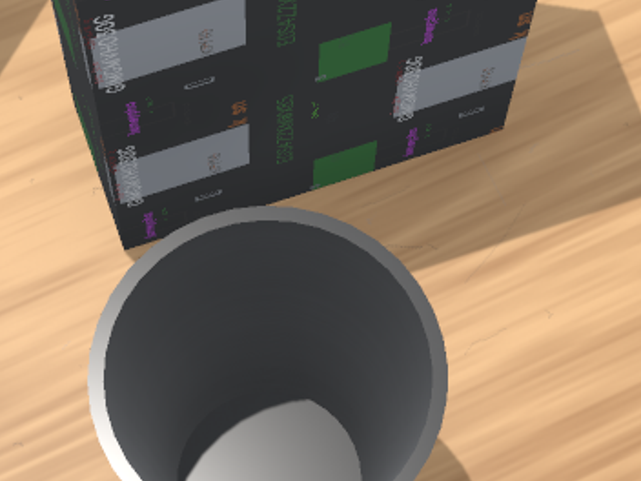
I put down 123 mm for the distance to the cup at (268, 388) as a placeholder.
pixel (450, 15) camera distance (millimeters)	459
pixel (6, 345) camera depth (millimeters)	516
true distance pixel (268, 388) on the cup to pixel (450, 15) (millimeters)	103
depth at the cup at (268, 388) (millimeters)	508
